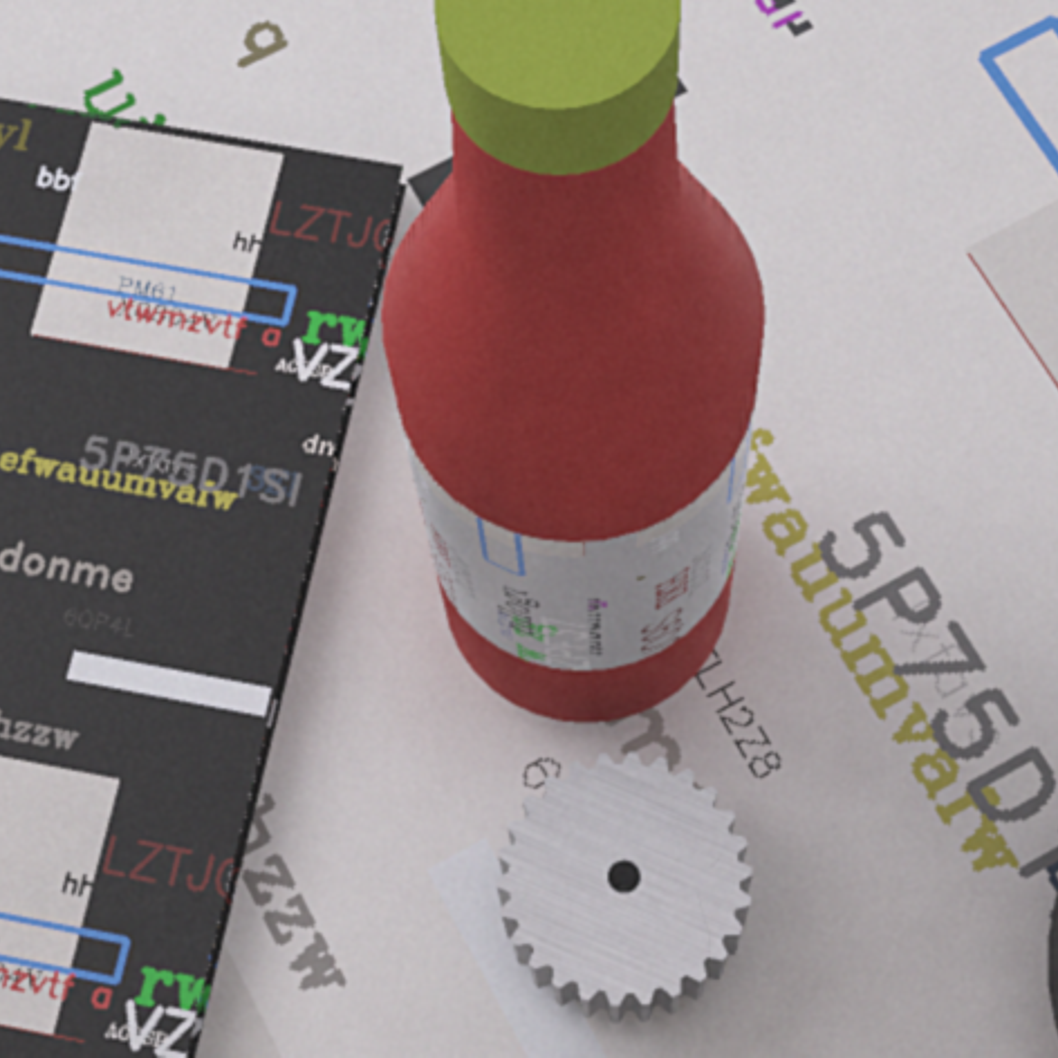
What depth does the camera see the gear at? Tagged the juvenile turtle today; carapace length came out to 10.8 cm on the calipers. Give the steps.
Physical size ≈ 4.8 cm
Endpoints: (496, 878), (749, 898)
Apparent size = √((749 - 496)² + (898 - 878)²) = 254 px
Focal length ≈ 2490 px
Distance = focal length · physical size / apparent size = 2490 · 4.8 / 254 = 47.1 cm
